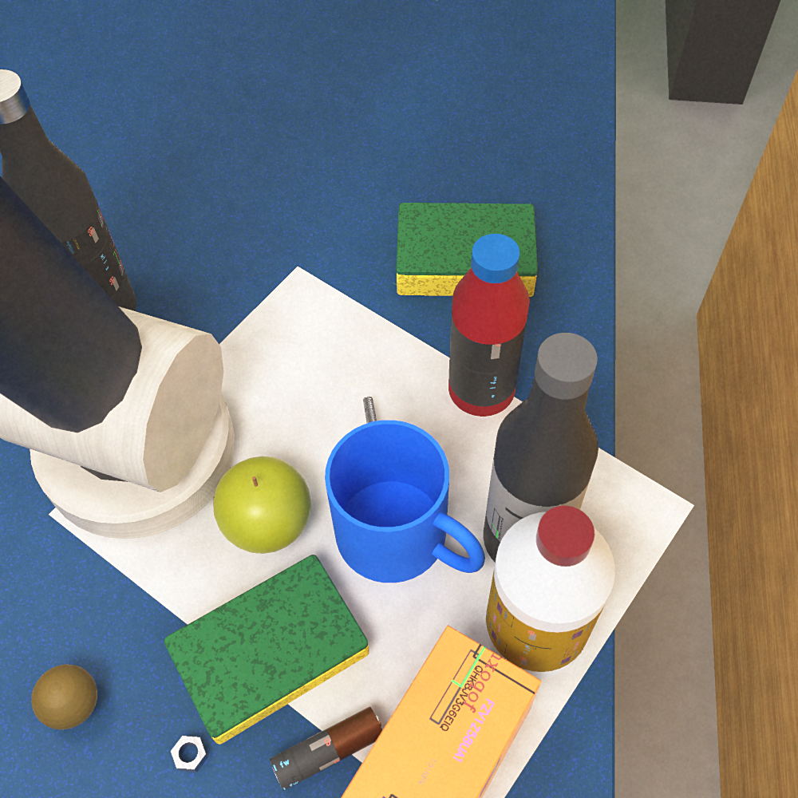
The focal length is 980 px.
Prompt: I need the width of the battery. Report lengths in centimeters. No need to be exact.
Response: Approximately 2 cm.

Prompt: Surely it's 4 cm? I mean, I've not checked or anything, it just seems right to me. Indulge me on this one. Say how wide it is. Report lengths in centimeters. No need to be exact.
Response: I'd estimate 2 cm.

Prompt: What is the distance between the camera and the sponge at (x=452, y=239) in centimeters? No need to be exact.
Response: About 79 cm from the camera.

